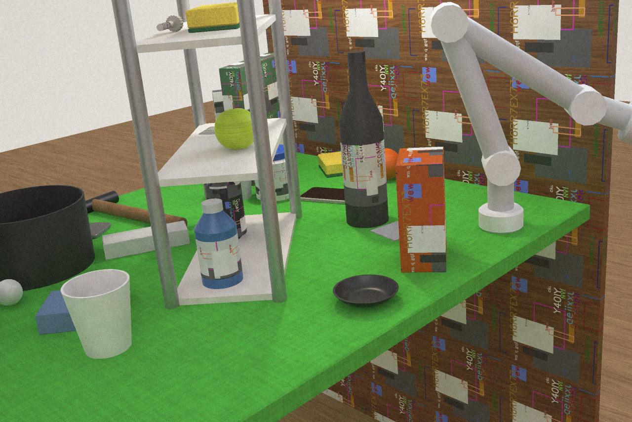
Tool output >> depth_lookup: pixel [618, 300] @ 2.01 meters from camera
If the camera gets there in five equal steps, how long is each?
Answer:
That comes to 0.402 meters.
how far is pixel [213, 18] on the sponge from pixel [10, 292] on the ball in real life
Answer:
It comes to 0.41 meters.
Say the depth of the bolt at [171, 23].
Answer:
0.853 meters from the camera.
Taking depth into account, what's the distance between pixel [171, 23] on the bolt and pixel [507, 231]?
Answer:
I get 0.505 meters.
